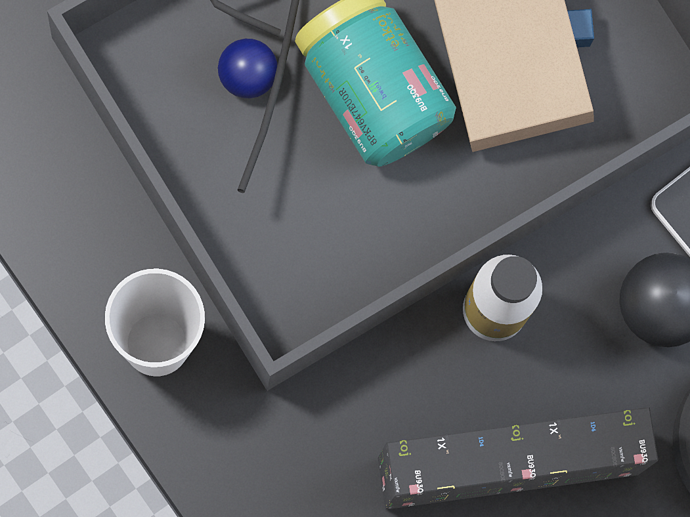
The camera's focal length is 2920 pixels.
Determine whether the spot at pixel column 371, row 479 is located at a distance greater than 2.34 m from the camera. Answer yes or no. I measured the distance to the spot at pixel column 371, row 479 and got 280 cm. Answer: Yes.
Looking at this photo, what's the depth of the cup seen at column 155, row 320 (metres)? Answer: 2.81 m.
